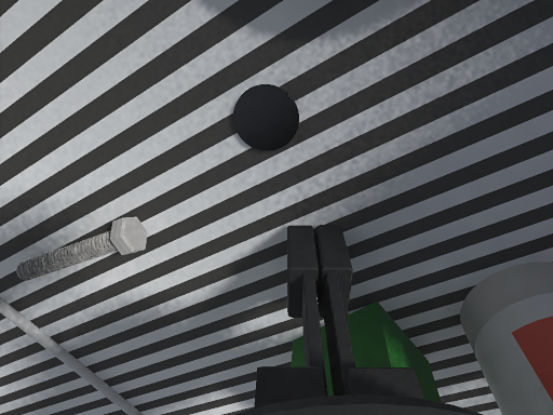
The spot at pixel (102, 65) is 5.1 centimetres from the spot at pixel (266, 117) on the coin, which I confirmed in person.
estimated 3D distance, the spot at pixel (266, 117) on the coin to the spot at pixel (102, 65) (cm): 5.1
